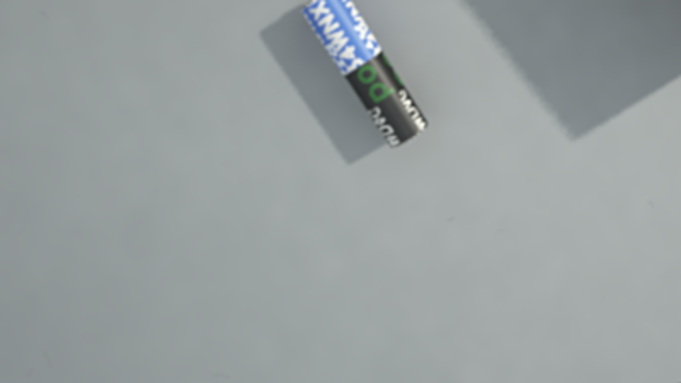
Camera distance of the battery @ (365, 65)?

23.5 centimeters

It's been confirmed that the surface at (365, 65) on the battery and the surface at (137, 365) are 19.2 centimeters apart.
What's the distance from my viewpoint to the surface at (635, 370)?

28.3 centimeters

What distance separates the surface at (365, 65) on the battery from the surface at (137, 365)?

19.2 centimeters

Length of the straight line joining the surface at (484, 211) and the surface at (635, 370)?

11 centimeters

